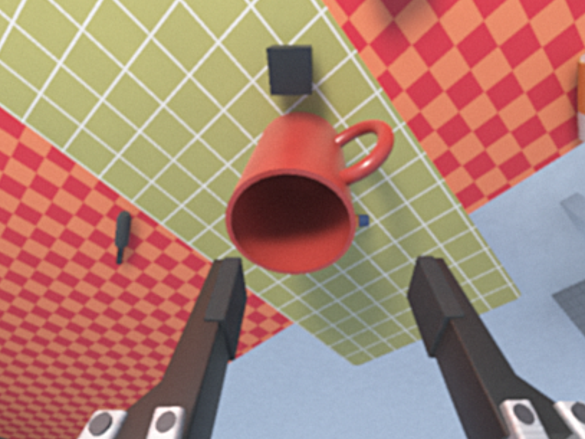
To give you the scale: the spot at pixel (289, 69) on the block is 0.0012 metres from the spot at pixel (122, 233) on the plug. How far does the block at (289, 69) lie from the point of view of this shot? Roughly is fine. 0.19 metres from the camera.
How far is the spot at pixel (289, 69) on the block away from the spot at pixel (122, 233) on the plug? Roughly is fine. It looks closer to 0.23 metres, so I'd double-check that 0.0012 metres.
